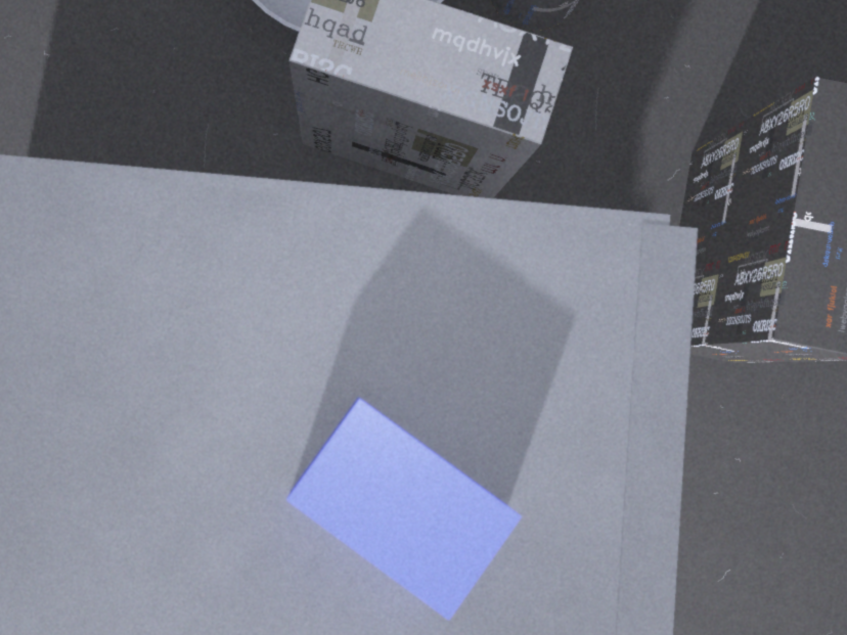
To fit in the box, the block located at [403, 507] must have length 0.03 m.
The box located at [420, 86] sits 0.55 m from the camera.
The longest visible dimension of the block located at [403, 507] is 0.05 m.
